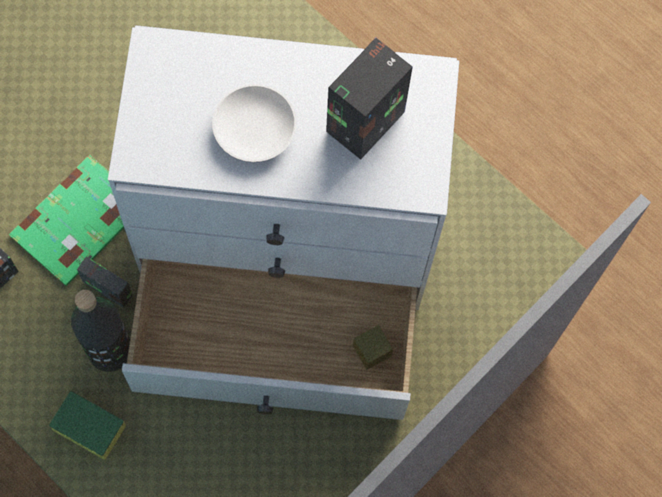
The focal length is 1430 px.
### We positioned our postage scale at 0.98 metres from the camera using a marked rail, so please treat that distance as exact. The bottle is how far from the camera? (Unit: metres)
2.22

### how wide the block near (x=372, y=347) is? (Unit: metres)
0.05

